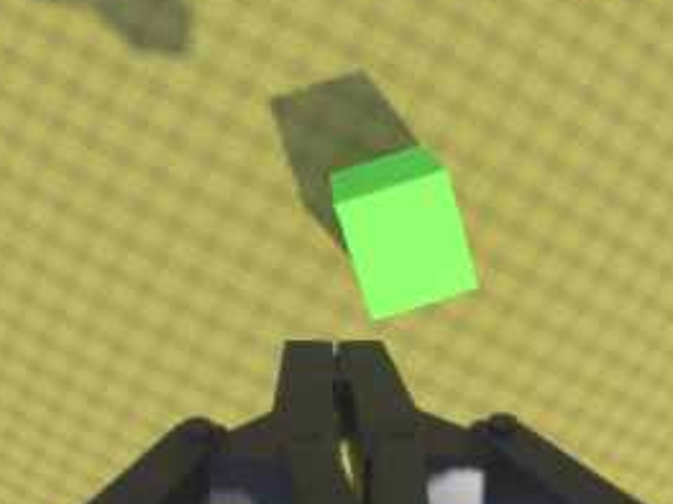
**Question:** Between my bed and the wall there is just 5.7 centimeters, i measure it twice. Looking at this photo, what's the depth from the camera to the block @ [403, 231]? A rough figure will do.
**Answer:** 19 centimeters

